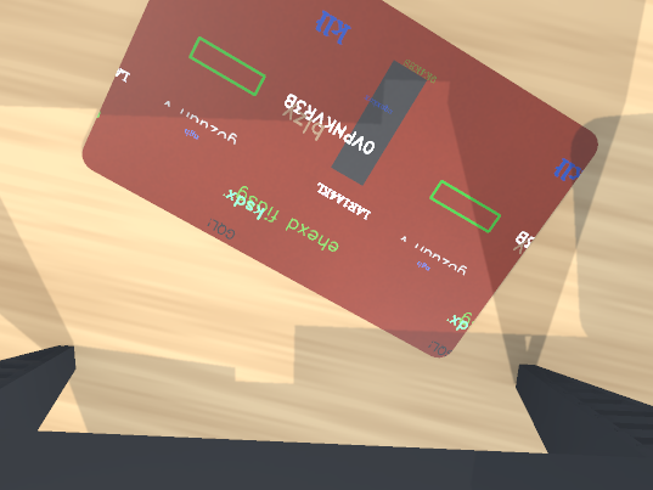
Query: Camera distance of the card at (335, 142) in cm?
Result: 10.5 centimetres.
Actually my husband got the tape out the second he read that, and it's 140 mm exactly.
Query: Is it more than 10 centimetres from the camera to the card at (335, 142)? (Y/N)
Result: Y.
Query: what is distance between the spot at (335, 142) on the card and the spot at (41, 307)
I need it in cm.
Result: 9.5 centimetres.
